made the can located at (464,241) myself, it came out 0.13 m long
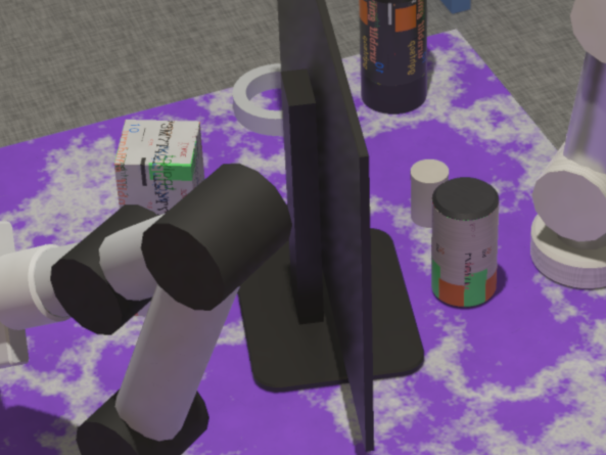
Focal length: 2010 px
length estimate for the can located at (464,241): 0.13 m
